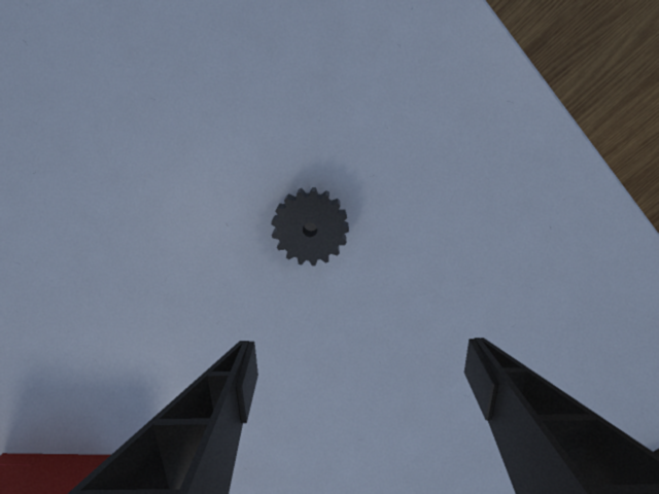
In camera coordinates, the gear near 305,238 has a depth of 253 mm.
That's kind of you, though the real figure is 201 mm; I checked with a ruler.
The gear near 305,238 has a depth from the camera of 201 mm.
